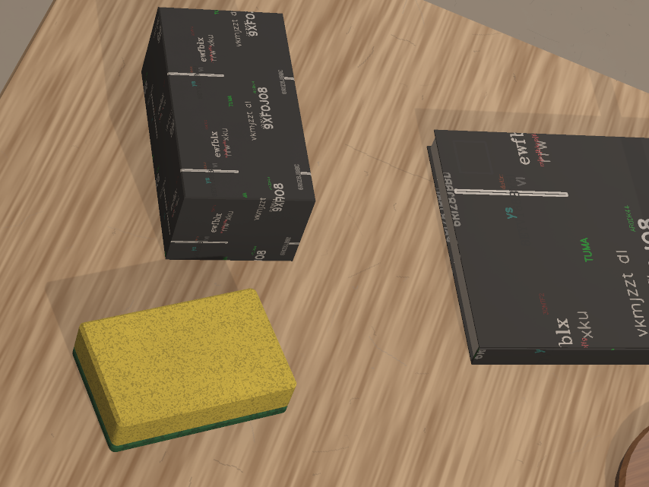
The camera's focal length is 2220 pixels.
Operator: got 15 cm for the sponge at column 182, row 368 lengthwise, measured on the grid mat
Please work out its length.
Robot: 15 cm
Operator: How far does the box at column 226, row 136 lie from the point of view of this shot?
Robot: 174.8 cm
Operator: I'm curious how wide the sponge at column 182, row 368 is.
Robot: 10.1 cm
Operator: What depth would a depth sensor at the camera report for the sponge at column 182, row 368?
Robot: 166.6 cm
